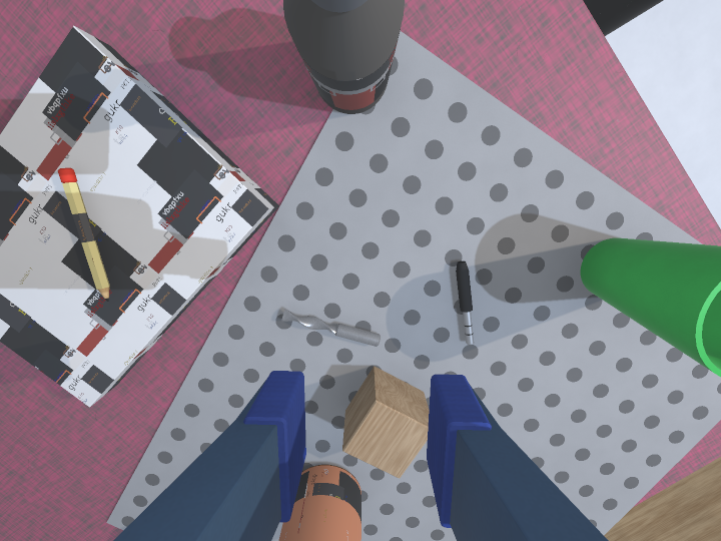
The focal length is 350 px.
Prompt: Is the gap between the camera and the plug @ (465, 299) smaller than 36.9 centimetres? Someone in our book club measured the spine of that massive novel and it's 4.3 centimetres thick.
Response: yes

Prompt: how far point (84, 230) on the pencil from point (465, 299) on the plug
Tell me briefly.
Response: Around 27.3 centimetres.

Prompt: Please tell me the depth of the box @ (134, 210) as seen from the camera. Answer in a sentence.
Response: That's 23.5 centimetres.

